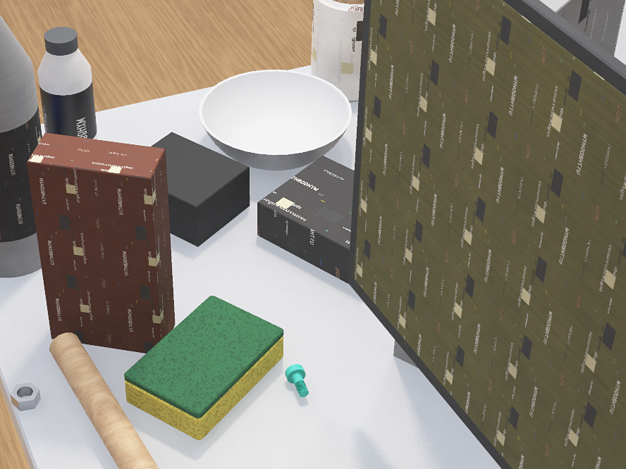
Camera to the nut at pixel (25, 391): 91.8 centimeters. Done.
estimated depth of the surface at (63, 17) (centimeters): 246.3
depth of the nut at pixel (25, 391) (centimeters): 91.8
